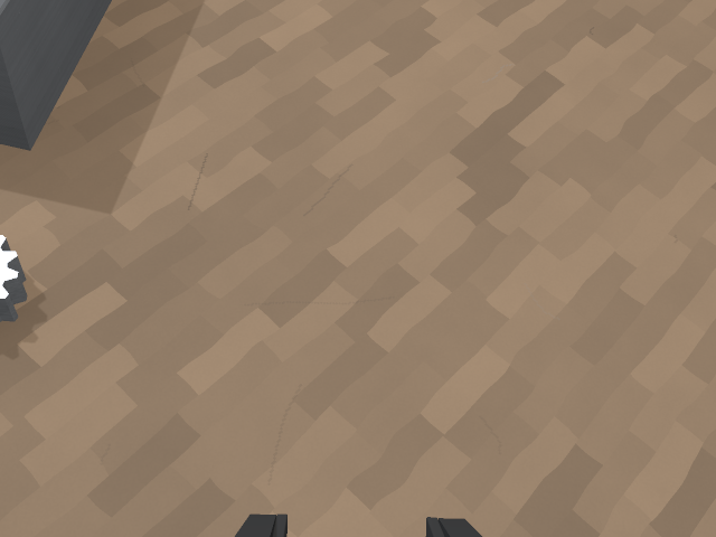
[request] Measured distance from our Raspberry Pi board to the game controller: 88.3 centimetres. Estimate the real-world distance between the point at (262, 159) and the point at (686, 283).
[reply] 16.6 centimetres
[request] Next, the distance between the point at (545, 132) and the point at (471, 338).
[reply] 10.8 centimetres
